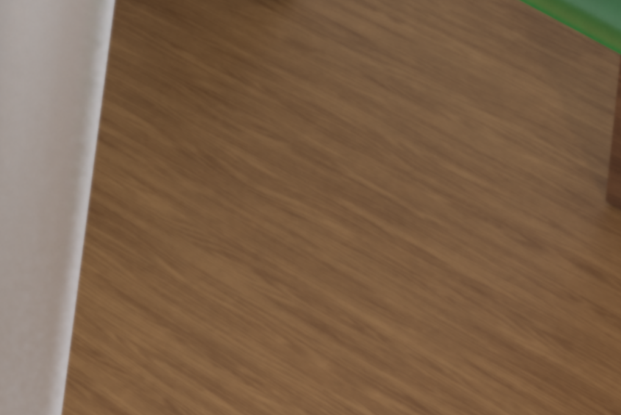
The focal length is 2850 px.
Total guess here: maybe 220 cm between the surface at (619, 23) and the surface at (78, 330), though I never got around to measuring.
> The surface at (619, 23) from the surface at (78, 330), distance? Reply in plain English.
~187 cm
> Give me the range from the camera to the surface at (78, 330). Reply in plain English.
Roughly 252.8 cm.
